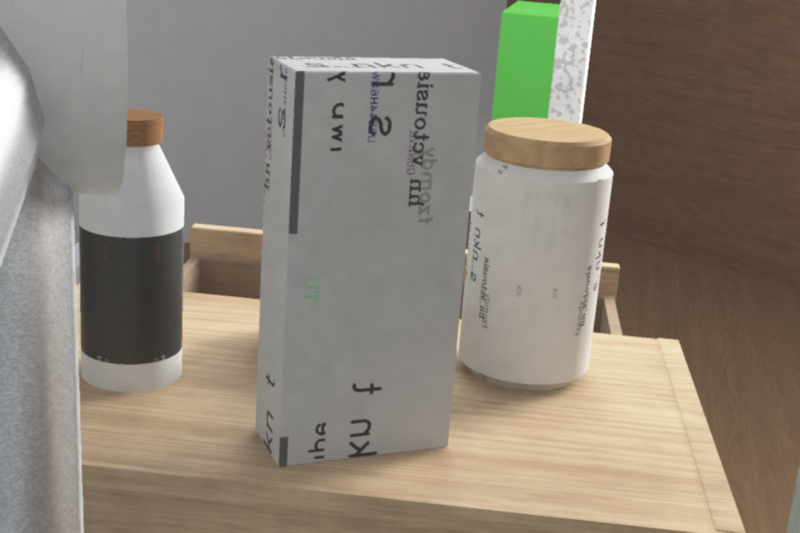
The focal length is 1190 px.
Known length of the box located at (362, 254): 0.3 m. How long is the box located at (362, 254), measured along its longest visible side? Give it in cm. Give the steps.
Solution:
Real size ≈ 30.0 cm (from the question)
No estimate is needed, so the answer is 30.0 cm.
